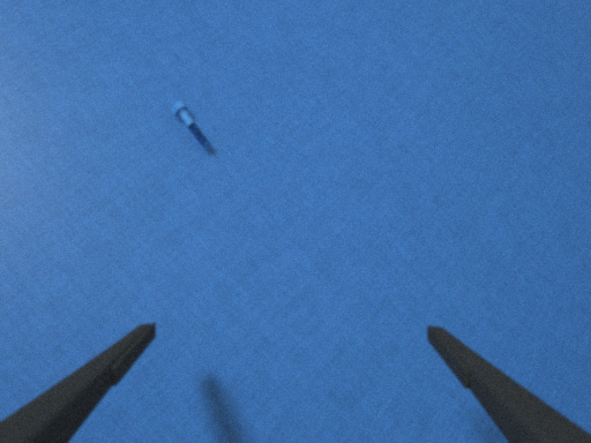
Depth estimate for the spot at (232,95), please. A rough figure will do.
About 0.21 m.
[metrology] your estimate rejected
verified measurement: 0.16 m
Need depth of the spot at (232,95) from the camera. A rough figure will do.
0.16 m.
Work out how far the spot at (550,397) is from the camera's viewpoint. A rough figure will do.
About 0.15 m.
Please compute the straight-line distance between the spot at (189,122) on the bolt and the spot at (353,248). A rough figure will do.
About 0.07 m.
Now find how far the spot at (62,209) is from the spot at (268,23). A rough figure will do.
About 0.11 m.
